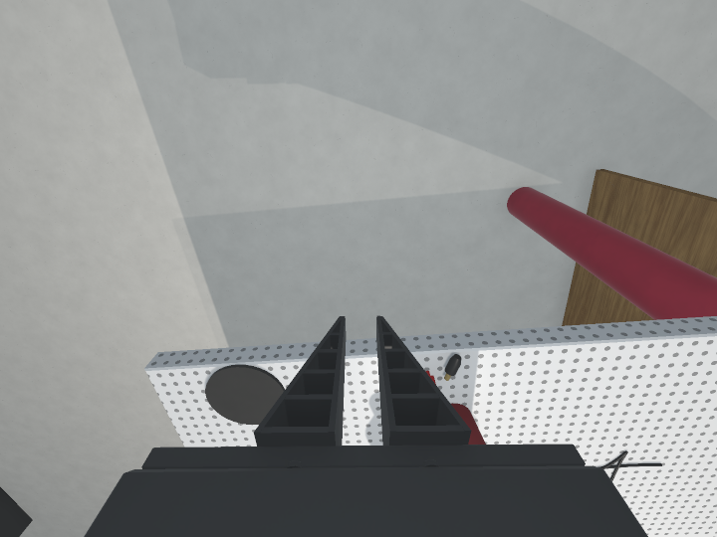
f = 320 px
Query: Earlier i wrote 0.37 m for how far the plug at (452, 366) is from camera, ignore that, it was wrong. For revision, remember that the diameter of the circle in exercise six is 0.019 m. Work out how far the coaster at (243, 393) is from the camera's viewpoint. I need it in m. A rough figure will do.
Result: 0.35 m
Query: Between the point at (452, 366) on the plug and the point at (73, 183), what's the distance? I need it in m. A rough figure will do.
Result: 1.18 m
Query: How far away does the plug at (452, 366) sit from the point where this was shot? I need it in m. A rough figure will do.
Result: 0.32 m
